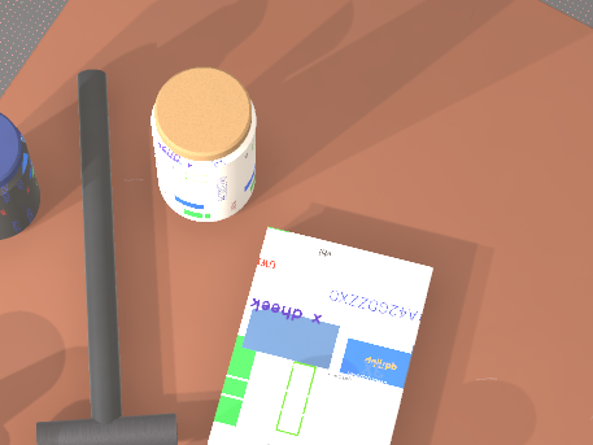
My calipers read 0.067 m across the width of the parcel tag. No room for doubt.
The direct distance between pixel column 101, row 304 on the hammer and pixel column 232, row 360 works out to 0.12 m.
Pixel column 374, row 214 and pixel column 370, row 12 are 0.19 m apart.
